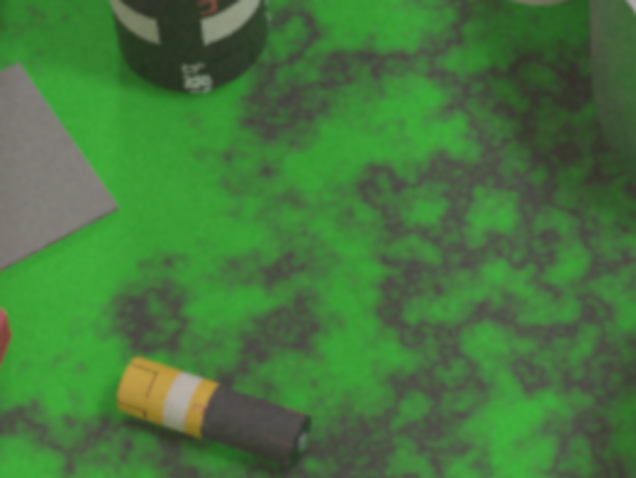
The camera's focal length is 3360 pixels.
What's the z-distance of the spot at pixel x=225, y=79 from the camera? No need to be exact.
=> 1.3 metres
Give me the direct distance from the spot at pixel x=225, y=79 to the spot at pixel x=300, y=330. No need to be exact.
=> 0.1 metres
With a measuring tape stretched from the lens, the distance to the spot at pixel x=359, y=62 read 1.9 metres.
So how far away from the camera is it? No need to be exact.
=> 1.9 metres
